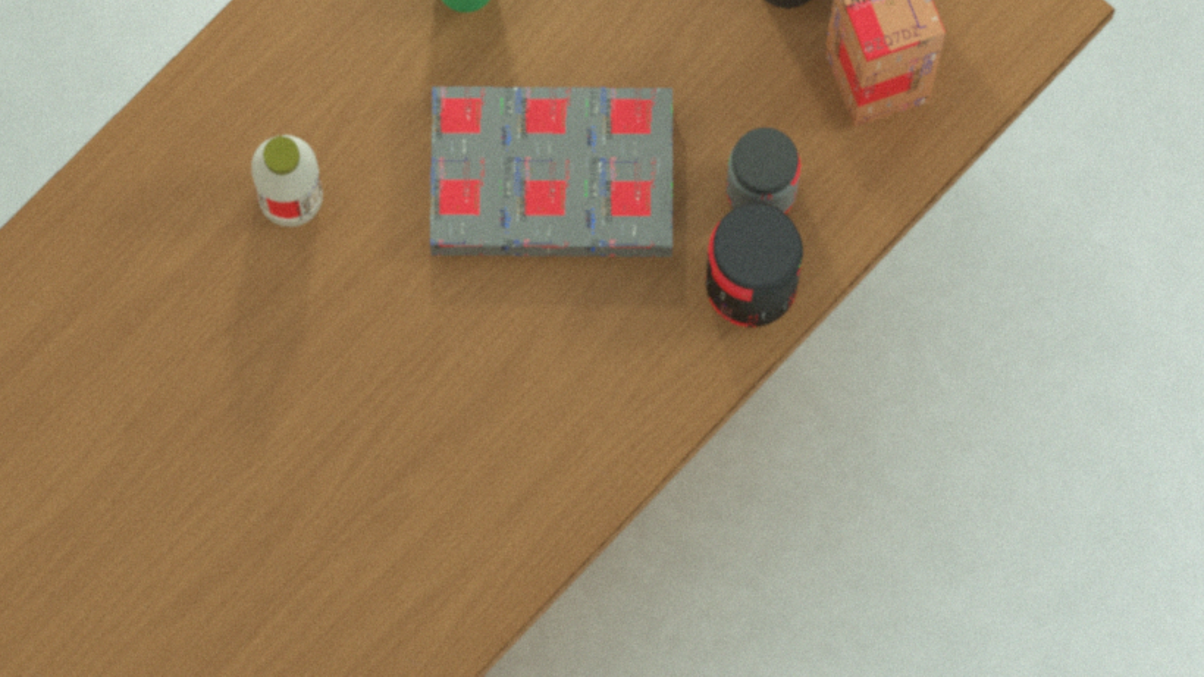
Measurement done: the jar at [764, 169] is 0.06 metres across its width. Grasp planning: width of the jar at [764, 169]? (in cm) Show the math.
Physical size = 6.0 cm (as stated)
So the width is 6.0 cm.
